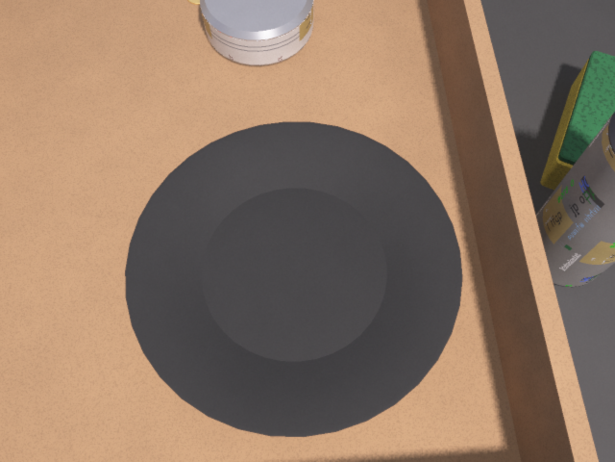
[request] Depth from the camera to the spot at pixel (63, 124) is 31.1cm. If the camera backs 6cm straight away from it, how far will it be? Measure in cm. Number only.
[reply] 37.1
